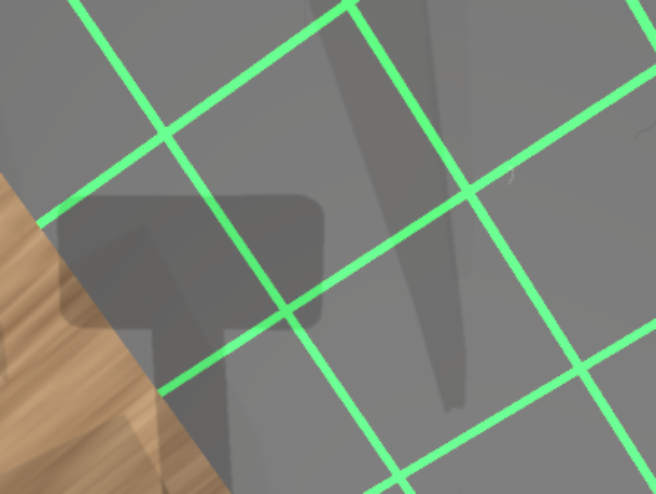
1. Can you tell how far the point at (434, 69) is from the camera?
It's 0.14 meters away.
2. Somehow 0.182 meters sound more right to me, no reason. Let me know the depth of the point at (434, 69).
Roughly 0.14 meters.
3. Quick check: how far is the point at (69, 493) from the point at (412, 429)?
That's roughly 0.077 meters.
